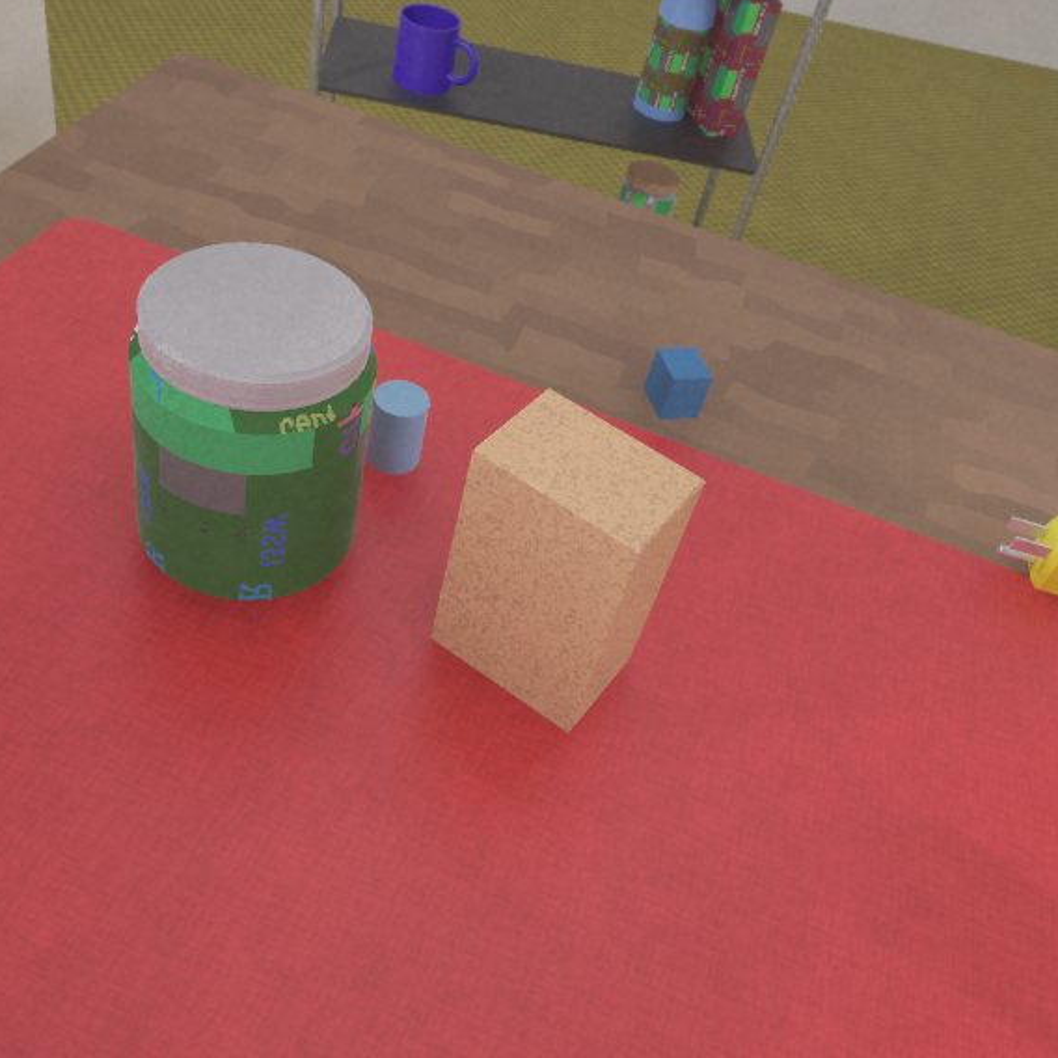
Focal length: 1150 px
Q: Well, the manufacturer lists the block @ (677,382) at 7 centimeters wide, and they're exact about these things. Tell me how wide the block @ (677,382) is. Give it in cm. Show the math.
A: Actual size = 7.0 cm (given)
There's nothing to calculate: the width is 7.0 cm.
